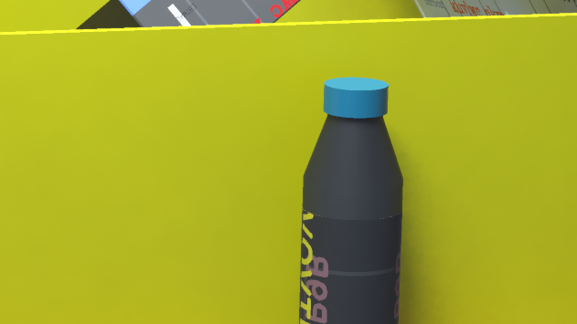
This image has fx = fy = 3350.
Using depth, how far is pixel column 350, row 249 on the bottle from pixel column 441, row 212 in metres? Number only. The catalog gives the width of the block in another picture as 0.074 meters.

0.08

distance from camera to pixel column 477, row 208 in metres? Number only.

1.62

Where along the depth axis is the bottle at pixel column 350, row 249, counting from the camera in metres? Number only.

1.55

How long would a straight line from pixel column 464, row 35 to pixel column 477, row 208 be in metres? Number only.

0.09

